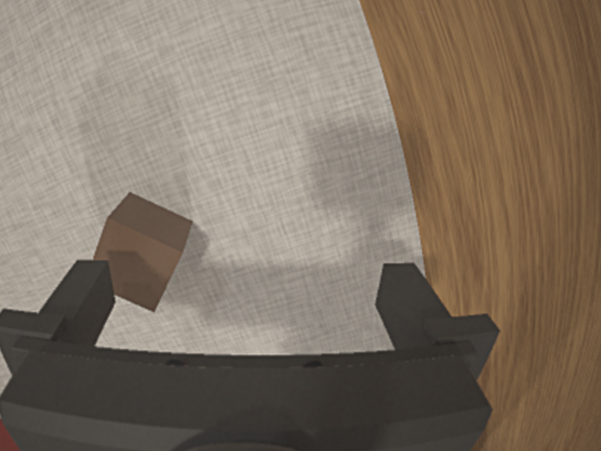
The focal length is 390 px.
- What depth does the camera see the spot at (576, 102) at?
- 7.7 inches
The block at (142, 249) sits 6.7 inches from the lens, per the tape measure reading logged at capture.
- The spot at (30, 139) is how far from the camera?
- 6.9 inches
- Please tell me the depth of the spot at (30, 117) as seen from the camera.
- 6.8 inches
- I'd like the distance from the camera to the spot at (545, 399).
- 13.5 inches
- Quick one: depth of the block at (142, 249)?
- 6.7 inches
